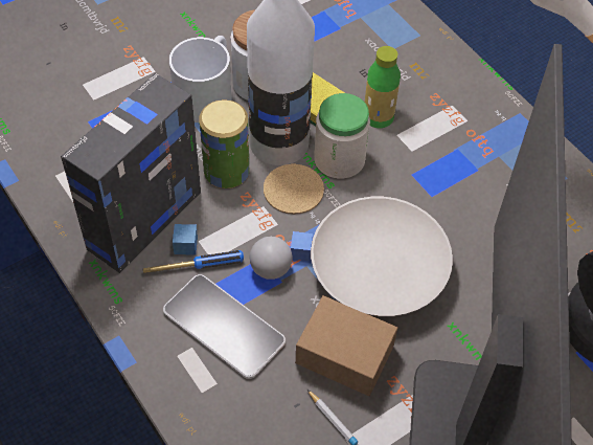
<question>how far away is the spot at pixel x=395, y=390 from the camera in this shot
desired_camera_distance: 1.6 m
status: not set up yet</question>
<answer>1.25 m</answer>
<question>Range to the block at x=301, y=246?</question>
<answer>1.34 m</answer>
